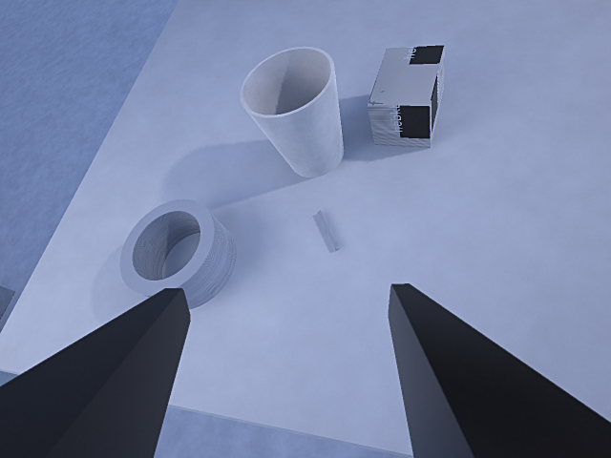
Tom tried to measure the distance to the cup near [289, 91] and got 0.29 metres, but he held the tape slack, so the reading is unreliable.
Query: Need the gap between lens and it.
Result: ~0.386 metres
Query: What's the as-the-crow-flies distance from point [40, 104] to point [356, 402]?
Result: ~2.709 metres
